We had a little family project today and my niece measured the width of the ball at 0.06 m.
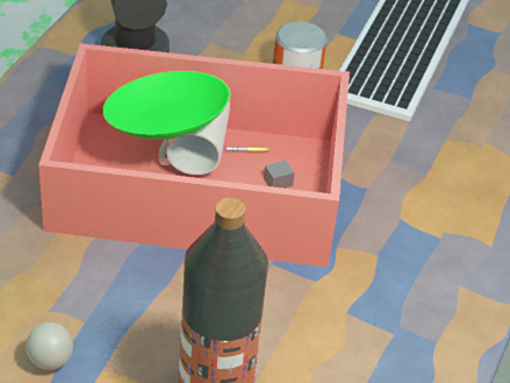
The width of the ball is 0.06 m.
